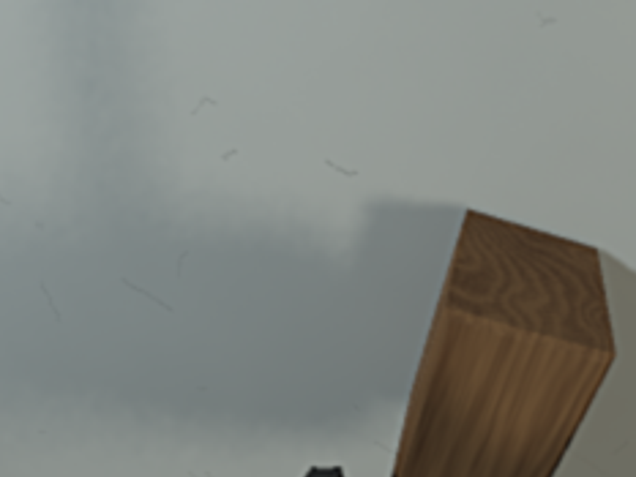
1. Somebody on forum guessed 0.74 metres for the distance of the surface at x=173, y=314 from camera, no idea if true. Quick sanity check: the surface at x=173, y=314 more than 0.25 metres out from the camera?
no
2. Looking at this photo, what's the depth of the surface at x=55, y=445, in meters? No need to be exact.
0.21 metres
